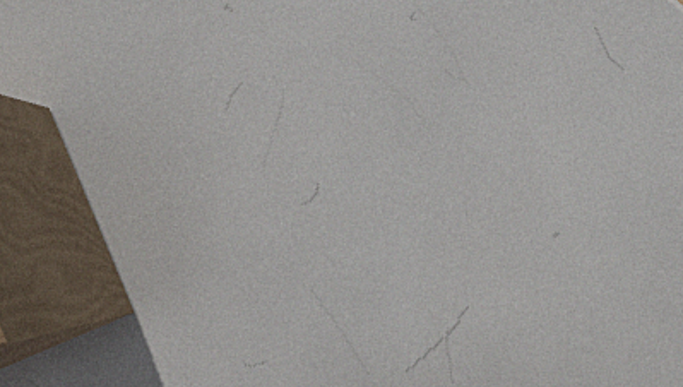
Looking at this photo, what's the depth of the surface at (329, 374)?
0.121 metres
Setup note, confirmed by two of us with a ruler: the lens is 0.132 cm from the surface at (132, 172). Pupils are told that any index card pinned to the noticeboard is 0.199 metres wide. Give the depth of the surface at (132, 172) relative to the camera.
About 0.132 metres, going by the photo. Is 0.132 cm a typo?
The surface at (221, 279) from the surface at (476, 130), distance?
0.057 metres
